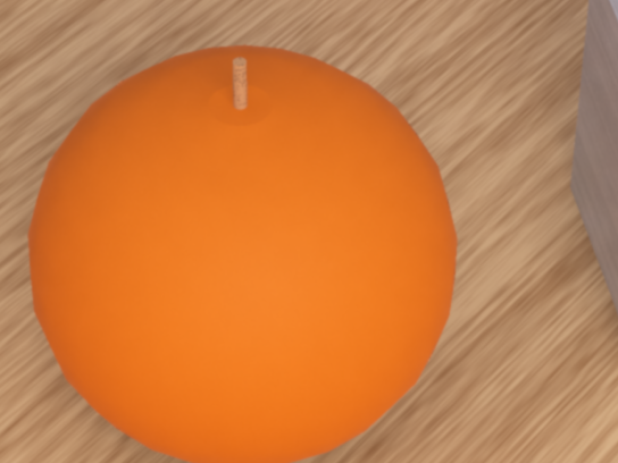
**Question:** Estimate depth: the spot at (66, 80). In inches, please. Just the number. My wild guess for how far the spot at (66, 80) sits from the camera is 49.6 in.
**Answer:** 23.7

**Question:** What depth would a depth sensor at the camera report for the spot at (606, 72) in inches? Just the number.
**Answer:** 20.9

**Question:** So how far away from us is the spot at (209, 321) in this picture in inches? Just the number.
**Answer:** 18.3

